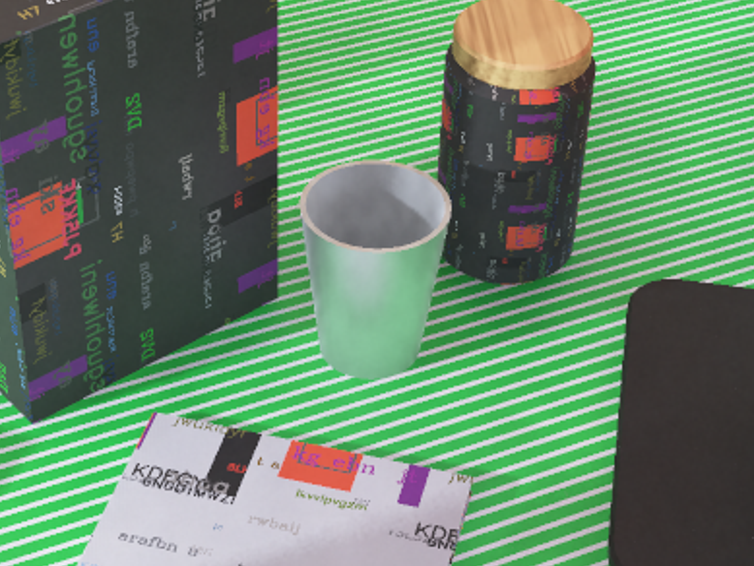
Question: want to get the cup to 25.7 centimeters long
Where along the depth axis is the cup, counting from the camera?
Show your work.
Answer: True size ~ 10.7 cm
Opposite edges: (369, 161), (399, 372)
Apparent size = sqrt((399 - 369)**2 + (372 - 161)**2) = 213 px
Focal length ~ 1830 px
Distance from the camera = focal length * true size / apparent size = 1830 * 10.7 / 213 = 91.9 cm
